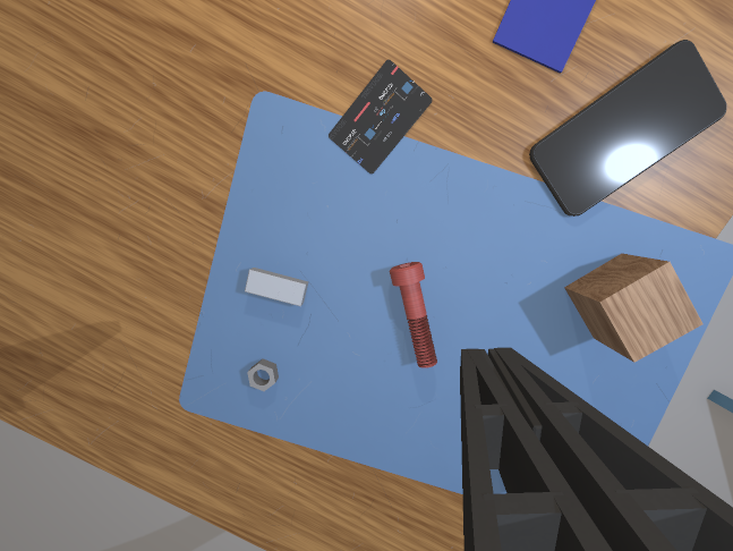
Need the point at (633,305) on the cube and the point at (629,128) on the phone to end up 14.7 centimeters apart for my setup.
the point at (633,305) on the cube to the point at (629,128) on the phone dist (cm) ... 15.6
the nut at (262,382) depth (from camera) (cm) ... 38.4
